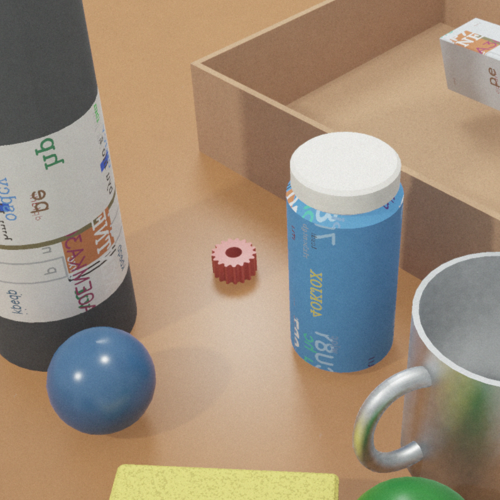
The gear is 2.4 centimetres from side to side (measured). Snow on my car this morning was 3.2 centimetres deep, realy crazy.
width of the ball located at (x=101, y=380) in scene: 4.7 centimetres
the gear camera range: 49.4 centimetres
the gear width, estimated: 2.4 centimetres
